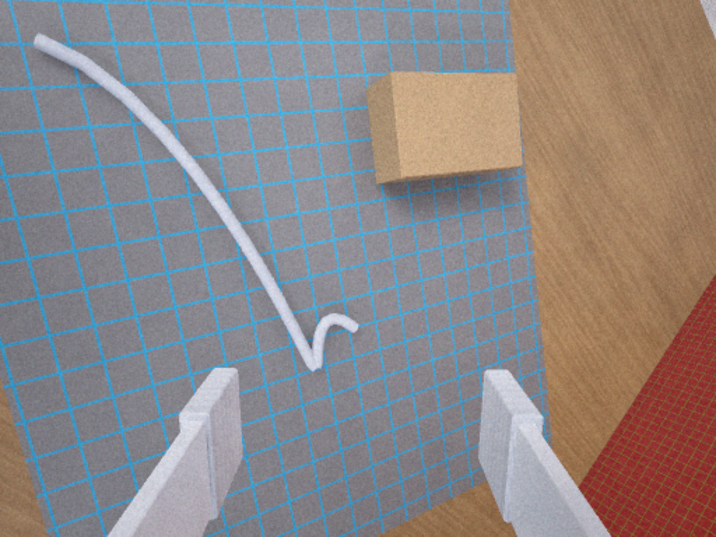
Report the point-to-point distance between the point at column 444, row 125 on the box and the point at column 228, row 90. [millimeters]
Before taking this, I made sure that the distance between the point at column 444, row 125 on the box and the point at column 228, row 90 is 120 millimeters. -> 120
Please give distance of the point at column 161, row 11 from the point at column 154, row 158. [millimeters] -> 72
